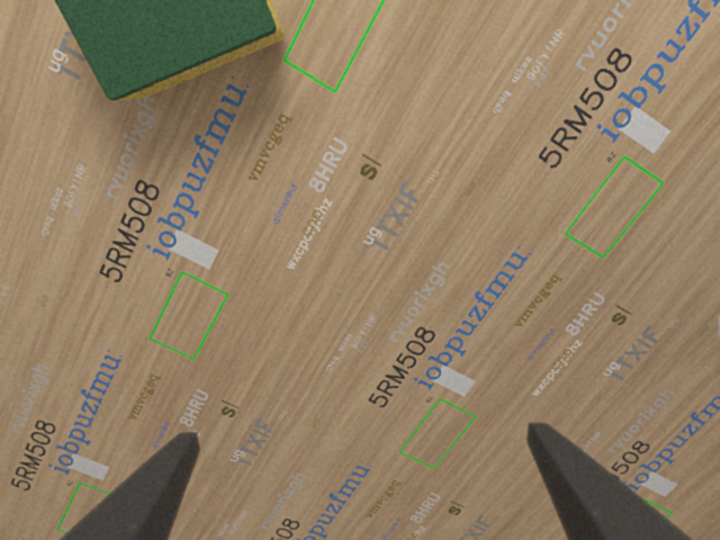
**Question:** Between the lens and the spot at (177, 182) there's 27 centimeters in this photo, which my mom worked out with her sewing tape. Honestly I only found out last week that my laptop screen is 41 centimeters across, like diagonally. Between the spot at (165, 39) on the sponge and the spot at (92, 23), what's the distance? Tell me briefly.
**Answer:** 3 centimeters

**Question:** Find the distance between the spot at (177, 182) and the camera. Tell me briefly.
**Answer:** It's 27 centimeters away.

